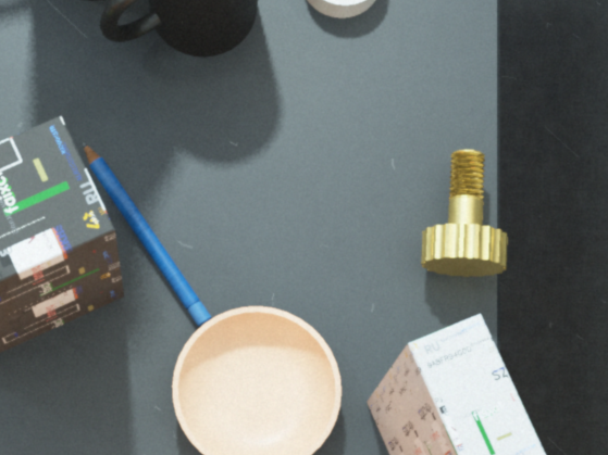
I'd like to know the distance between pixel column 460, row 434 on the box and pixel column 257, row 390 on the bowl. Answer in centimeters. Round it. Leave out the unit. 21
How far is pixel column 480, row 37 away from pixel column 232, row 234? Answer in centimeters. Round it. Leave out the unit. 19
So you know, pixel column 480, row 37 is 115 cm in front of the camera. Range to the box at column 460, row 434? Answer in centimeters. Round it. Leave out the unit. 88
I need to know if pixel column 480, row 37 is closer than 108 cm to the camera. No
